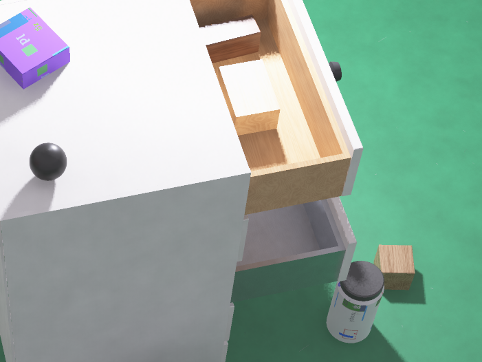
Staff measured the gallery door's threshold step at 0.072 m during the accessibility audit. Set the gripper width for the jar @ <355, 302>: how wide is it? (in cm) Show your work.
Distance from the camera ≈ 207.7 cm
Opposite edges: (333, 294), (377, 309)
Size in the image = √((377 − 333)² + (309 − 294)²) = 46 px
Focal length ≈ 1400 px
Real size = distance from the camera × size in the image ÷ focal length = 207.7 × 46 ÷ 1400 = 6.8 cm
